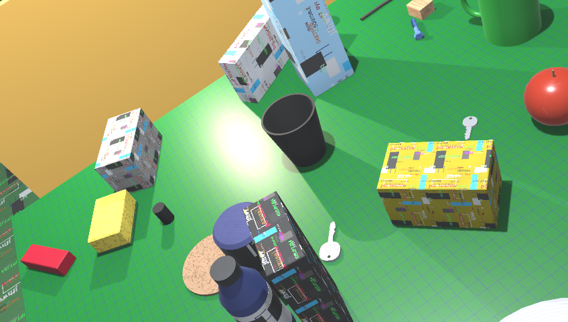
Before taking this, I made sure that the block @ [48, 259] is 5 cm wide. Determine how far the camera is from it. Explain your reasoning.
Actual span = 5.0 cm (as stated)
Edge pixels: (45, 271), (51, 247)
Apparent span = √((51 − 45)² + (271 − 247)²) = 25 px
Focal length ≈ 600 px
Distance = focal length × actual span ÷ apparent span = 600 × 5.0 ÷ 25 = 120.0 cm
